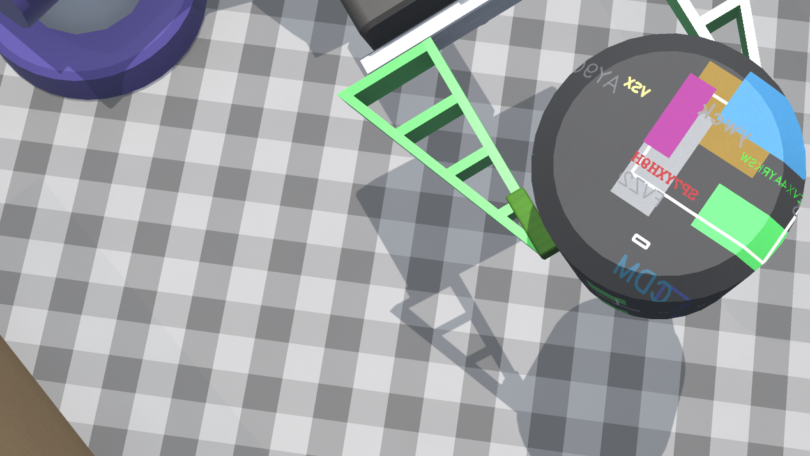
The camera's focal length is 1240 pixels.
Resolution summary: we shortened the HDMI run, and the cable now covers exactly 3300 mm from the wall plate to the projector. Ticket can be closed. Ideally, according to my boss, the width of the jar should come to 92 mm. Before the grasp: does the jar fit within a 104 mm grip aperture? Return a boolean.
true
